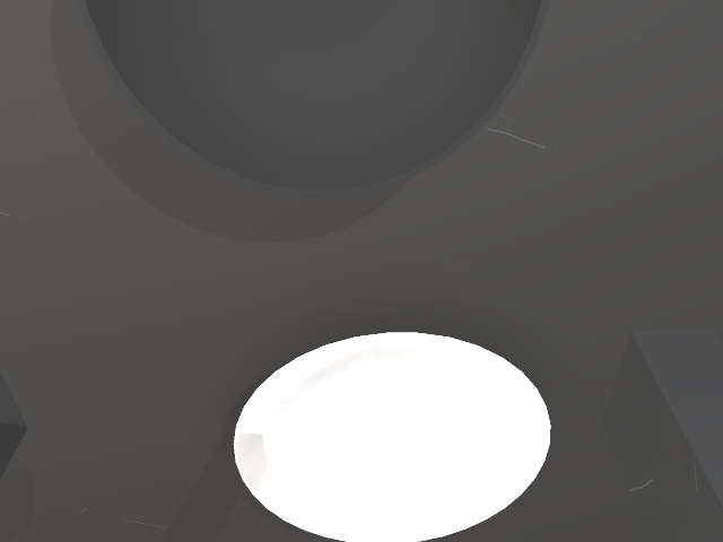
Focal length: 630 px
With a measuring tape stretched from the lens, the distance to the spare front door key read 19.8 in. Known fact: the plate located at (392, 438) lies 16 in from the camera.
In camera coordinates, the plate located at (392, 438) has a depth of 16 in.
